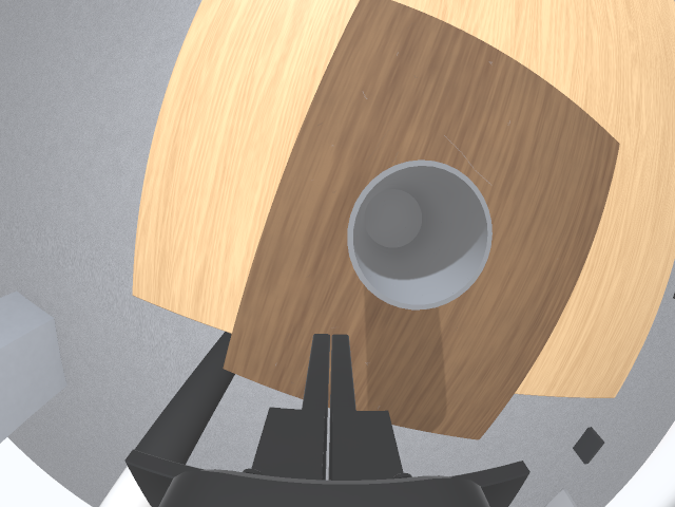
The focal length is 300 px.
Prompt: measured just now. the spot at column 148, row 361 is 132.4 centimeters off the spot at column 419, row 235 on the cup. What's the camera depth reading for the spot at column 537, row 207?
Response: 20 centimeters

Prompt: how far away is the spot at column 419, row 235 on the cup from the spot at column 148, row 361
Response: 132.4 centimeters

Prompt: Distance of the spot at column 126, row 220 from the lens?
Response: 93.9 centimeters

